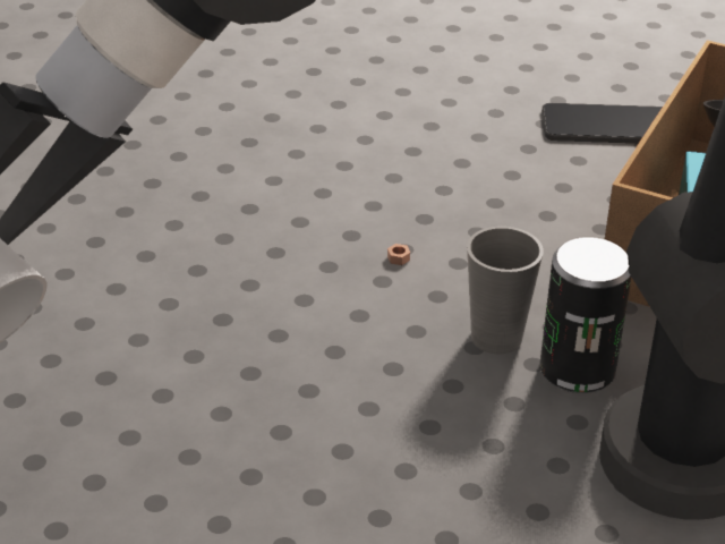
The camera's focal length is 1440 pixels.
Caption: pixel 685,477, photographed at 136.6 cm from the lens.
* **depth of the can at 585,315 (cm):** 145.2
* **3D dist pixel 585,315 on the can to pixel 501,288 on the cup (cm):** 9.8
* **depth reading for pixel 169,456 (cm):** 143.9
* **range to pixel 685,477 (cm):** 136.6
